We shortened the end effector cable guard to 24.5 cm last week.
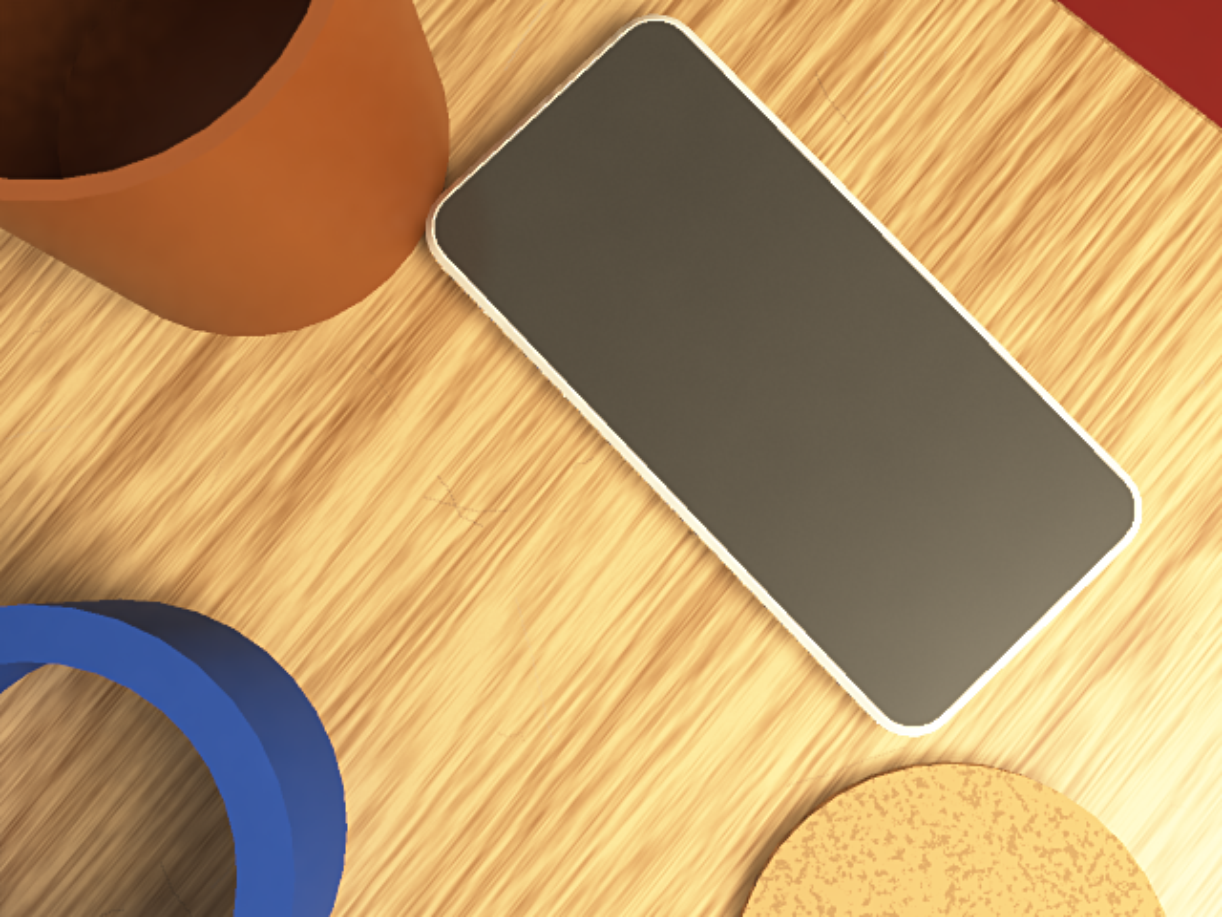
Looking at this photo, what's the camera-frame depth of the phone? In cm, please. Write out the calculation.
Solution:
Physical span ~ 7.3 cm
Edge pixels: (658, 493), (907, 250)
Apparent span = sqrt((907 - 658)**2 + (493 - 250)**2) = 348 px
Focal length ~ 1410 px
Depth = focal length * physical span / apparent span = 1410 * 7.3 / 348 = 29.6 cm
